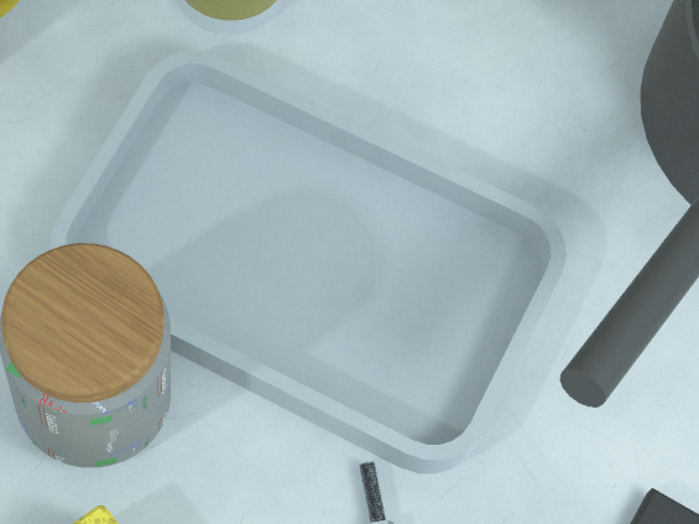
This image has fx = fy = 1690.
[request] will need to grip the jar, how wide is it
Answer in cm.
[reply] Approximately 7.5 cm.
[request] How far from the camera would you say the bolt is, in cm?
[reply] Approximately 81.3 cm.
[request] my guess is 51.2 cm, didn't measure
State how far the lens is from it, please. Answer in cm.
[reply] Approximately 81.3 cm.
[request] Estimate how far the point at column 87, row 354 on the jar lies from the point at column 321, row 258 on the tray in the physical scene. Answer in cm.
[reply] Approximately 18.1 cm.
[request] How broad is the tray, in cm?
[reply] Approximately 15.1 cm.
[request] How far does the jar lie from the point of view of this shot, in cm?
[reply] Approximately 73.5 cm.
